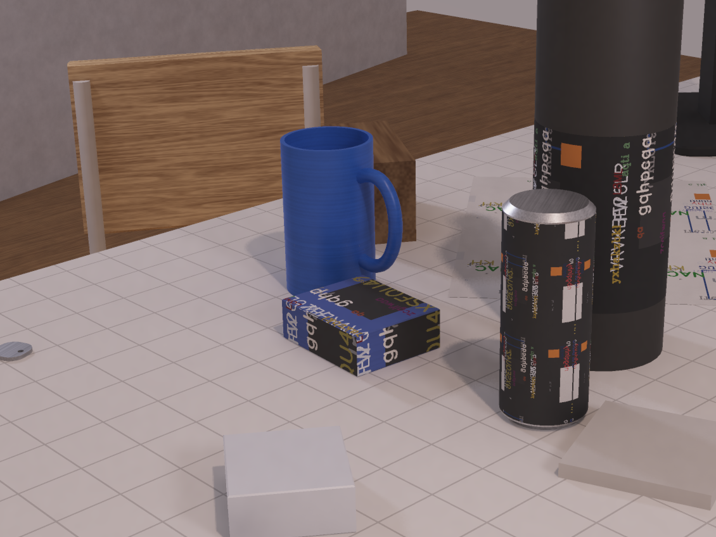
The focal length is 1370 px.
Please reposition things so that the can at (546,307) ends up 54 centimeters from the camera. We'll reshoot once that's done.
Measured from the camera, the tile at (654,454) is 75.3 centimeters away.
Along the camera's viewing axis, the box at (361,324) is 88.1 centimeters out.
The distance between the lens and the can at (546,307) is 77 centimeters.
